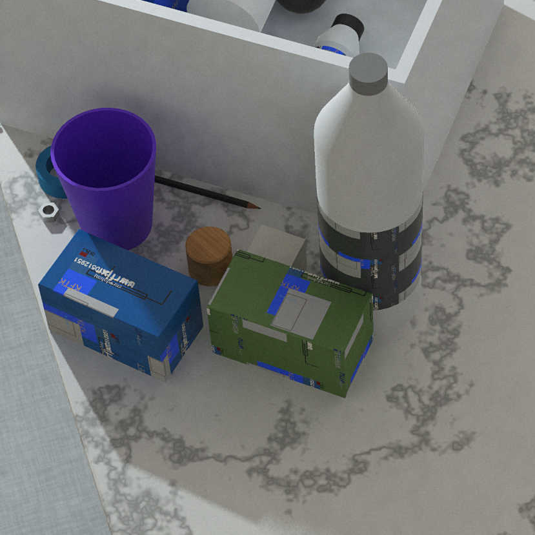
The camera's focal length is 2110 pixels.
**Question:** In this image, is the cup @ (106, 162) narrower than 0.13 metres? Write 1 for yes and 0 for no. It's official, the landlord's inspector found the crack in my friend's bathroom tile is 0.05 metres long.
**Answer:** 1

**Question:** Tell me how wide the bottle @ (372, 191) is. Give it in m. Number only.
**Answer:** 0.09

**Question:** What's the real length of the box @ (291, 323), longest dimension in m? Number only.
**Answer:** 0.14

